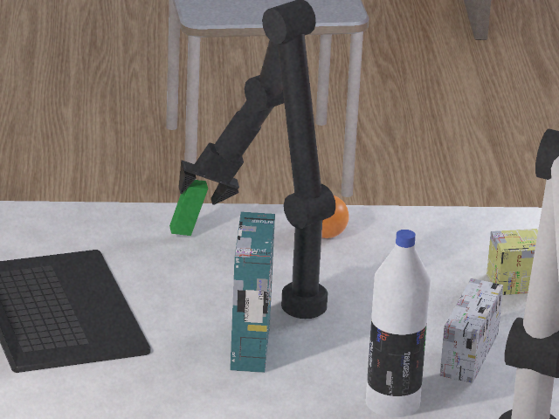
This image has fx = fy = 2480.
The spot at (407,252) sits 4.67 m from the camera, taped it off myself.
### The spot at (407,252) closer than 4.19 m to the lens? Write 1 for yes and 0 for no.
0

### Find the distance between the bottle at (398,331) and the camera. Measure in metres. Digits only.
4.71

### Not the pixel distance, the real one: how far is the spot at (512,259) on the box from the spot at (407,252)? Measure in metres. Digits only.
0.58

